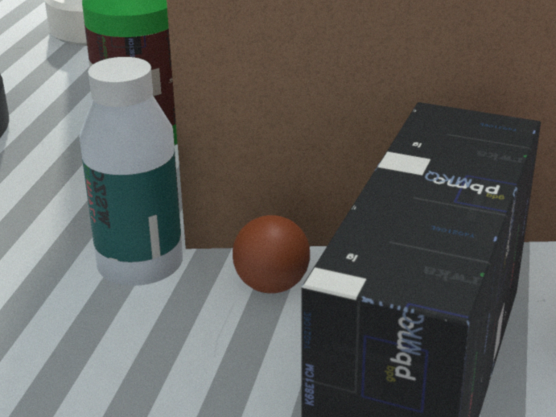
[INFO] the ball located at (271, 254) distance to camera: 46 centimeters
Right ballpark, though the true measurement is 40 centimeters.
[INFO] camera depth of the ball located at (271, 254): 40 centimeters
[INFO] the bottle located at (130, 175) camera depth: 40 centimeters
